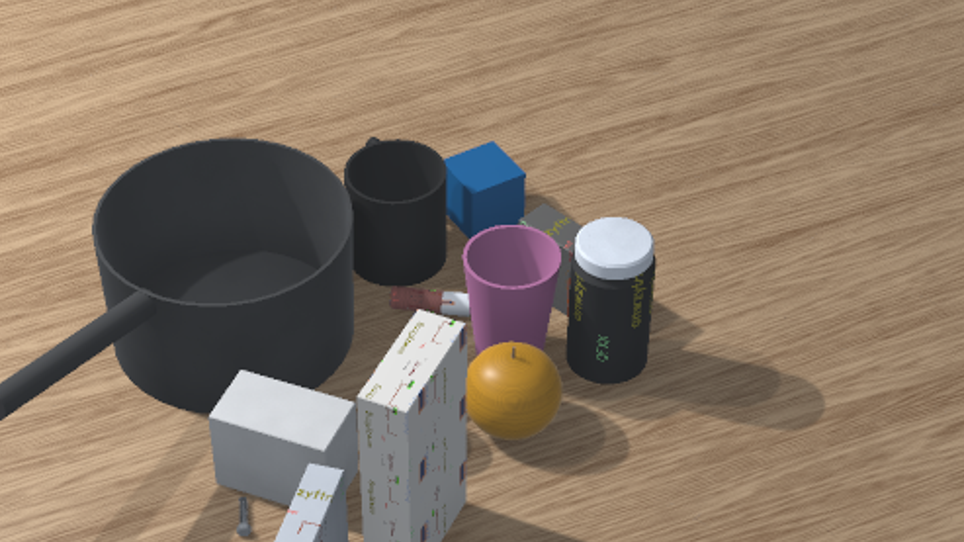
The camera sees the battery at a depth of 6 feet.
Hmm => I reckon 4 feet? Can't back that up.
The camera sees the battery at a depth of 6 feet.
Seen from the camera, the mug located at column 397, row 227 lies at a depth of 6 feet.
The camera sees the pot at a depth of 6 feet.
